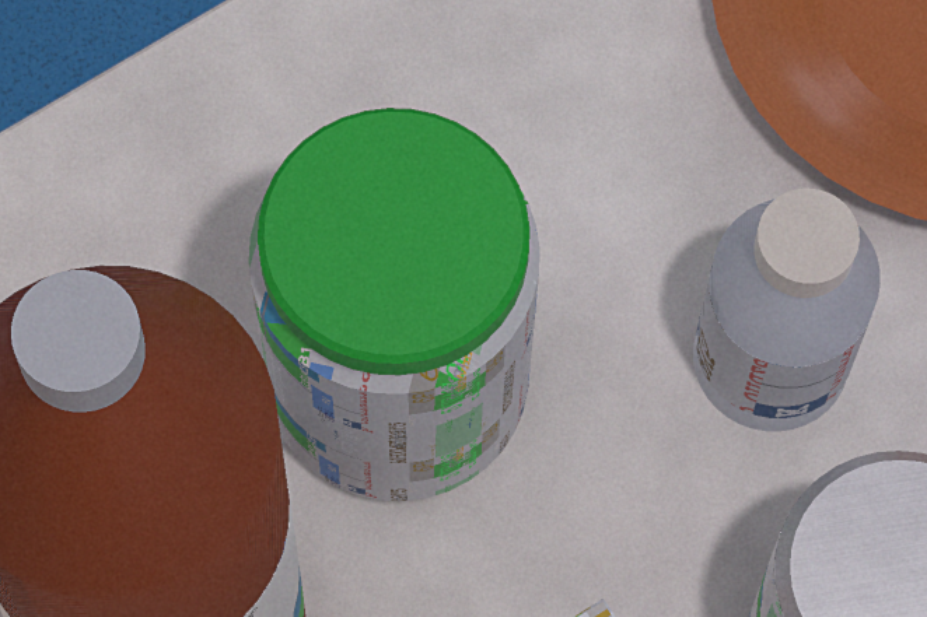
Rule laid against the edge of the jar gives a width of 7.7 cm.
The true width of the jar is 7.7 cm.
